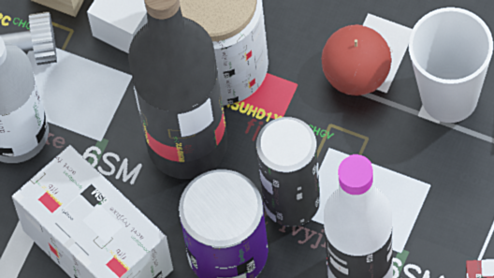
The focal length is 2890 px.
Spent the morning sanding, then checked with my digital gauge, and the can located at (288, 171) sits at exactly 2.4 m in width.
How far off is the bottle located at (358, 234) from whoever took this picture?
It's roughly 2.51 m from the lens.

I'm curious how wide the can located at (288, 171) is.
I think there's been a mix-up: it looks like 0.05 m, not 2.4 m.

